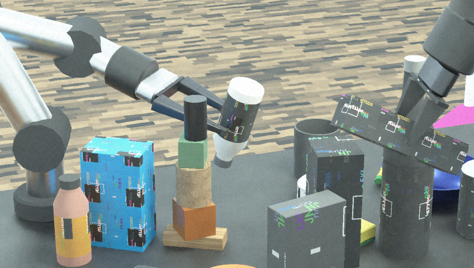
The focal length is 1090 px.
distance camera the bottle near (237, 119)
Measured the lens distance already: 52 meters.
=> That 52 meters doesn't fit this picture. I'd estimate 1.69 meters.
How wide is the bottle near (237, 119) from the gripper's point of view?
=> 0.06 meters
